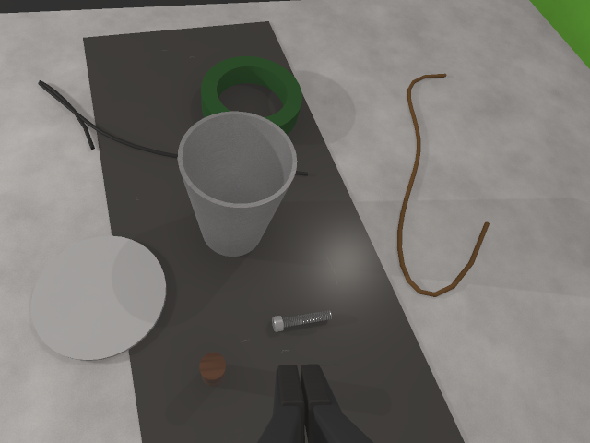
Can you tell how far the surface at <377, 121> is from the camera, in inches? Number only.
17.8
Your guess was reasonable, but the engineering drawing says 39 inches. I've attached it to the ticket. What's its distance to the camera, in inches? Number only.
39
